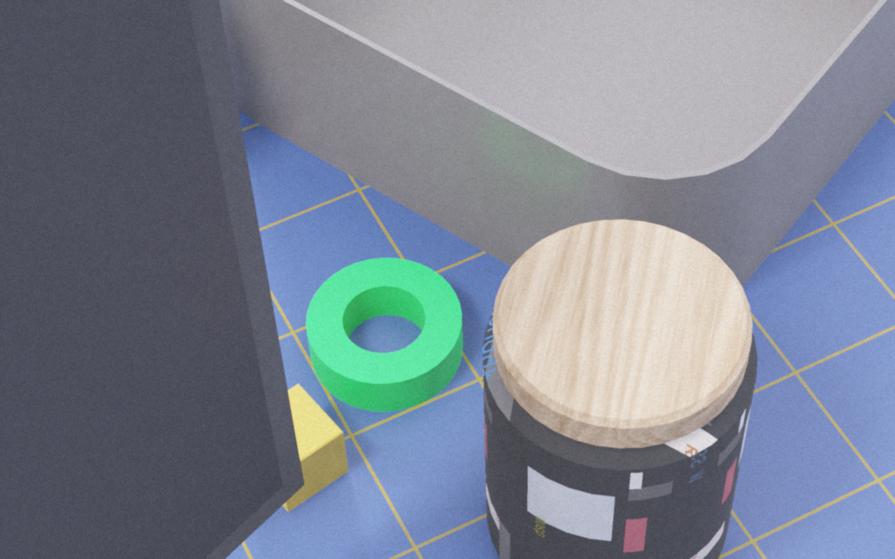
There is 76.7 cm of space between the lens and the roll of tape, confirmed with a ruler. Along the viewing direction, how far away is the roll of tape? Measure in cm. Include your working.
Depth = 76.7 cm (from the question)
So the depth is 76.7 cm.
